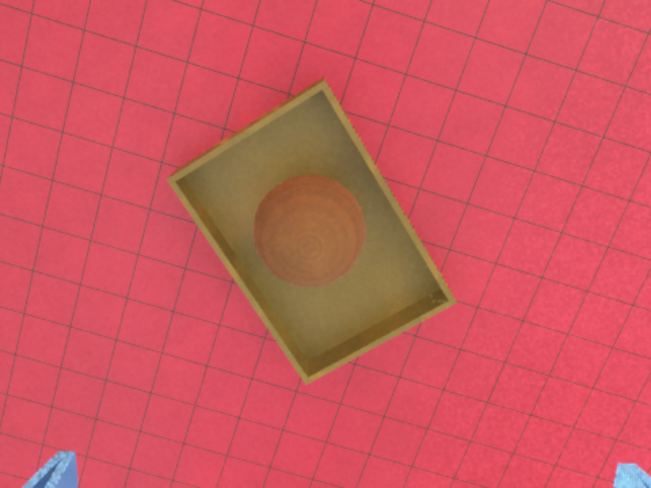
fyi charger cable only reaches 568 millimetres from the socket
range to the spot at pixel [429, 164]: 298 millimetres
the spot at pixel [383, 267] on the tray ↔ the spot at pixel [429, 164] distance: 46 millimetres
